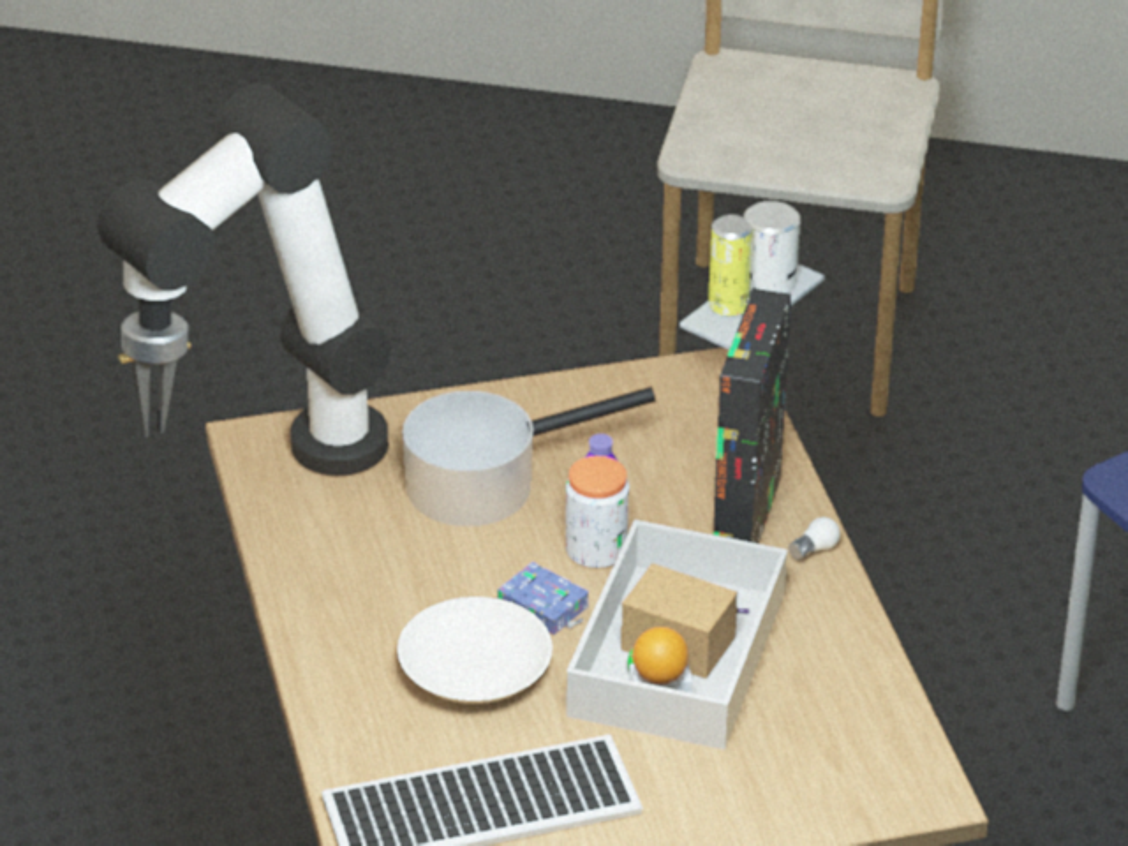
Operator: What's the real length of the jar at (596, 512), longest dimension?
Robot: About 0.14 metres.
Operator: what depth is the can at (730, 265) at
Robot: About 4.57 metres.
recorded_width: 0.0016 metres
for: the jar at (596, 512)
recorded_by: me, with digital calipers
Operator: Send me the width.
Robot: It looks closer to 0.08 metres, so I'd double-check that 0.0016 metres.
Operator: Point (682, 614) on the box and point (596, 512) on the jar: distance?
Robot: About 0.21 metres.
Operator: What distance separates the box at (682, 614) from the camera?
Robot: About 4.27 metres.
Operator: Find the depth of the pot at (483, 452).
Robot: About 4.64 metres.
